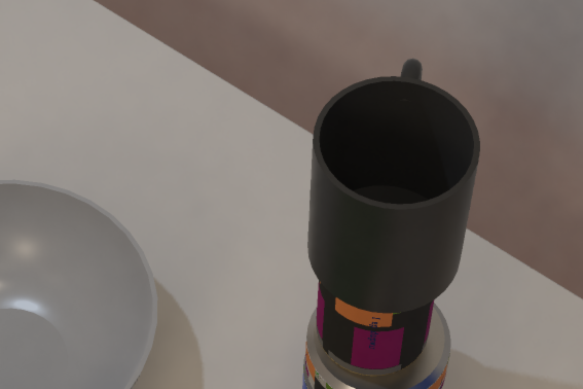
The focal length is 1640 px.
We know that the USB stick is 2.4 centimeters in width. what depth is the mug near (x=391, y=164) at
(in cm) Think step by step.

True span: about 7.8 cm
Edges: (310, 181), (472, 189)
Apparent span = sqrt((472 - 310)^2 + (189 - 181)^2) = 162 px
Depth = focal length * true span / apparent span = 1640 * 7.8 / 162 = 79.0 cm
